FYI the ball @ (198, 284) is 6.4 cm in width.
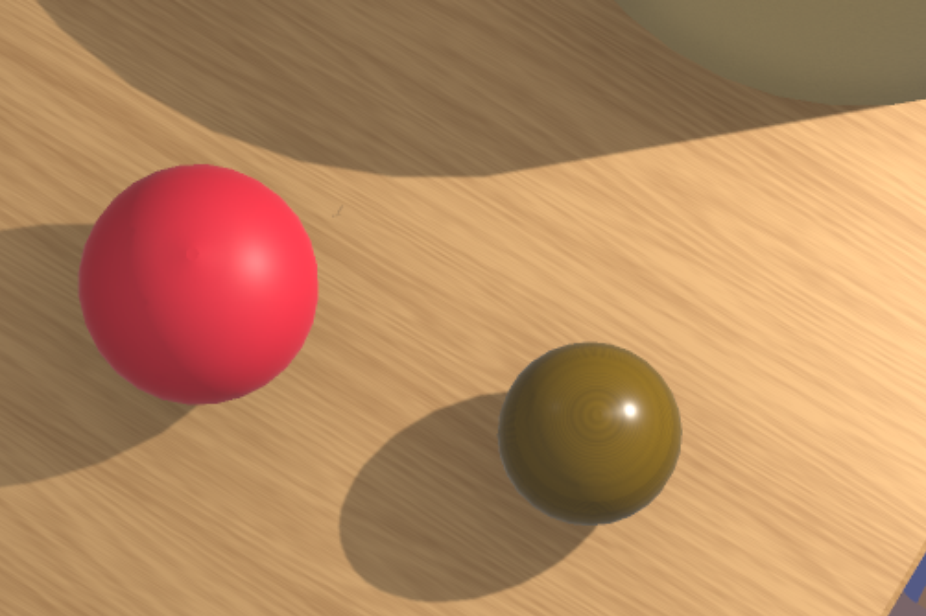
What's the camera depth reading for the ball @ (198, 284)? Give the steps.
Actual span = 6.4 cm (your figure)
Opposite edges: (80, 284), (316, 284)
Span in the image = 316 - 80 = 236 px
Focal length ≈ 2800 px
Distance from the camera = focal length × actual span / span in the image = 2800 × 6.4 / 236 = 75.9 cm
